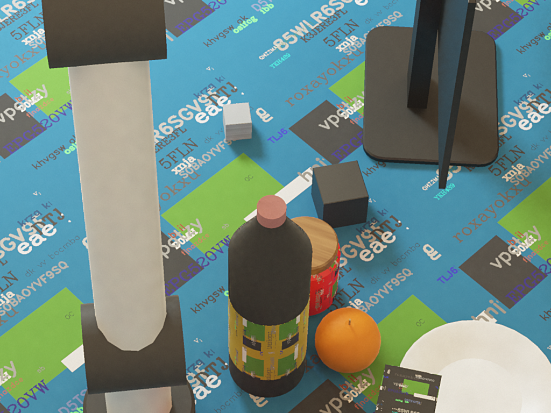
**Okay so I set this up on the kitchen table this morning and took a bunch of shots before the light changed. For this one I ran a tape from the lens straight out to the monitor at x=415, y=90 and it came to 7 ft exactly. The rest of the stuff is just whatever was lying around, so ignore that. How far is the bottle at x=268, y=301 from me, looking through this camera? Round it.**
That's 6 ft.

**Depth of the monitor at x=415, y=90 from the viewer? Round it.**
No need to estimate: it's 7 ft.

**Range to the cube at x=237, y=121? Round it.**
7 ft from the camera.

